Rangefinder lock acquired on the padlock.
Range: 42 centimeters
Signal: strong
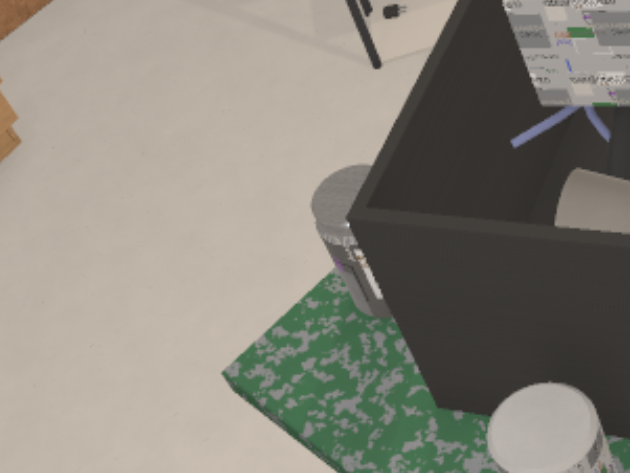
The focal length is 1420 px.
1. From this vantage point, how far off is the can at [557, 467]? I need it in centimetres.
About 88.4 centimeters.
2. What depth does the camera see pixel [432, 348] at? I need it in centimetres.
About 102 centimeters.
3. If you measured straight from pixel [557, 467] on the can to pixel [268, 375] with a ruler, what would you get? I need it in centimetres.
About 34.3 centimeters.
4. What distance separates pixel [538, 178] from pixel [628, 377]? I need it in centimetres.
About 28.6 centimeters.
